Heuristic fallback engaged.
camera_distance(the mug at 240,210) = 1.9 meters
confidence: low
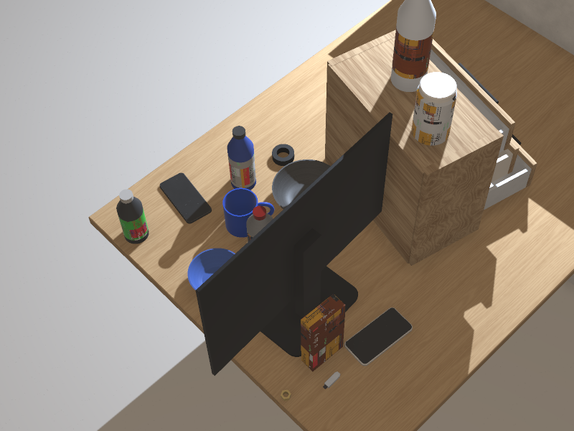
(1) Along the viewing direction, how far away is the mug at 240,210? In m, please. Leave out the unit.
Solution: 2.19
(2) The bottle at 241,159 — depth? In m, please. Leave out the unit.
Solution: 2.13
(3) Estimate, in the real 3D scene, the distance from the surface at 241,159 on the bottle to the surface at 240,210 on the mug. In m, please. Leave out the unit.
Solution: 0.13
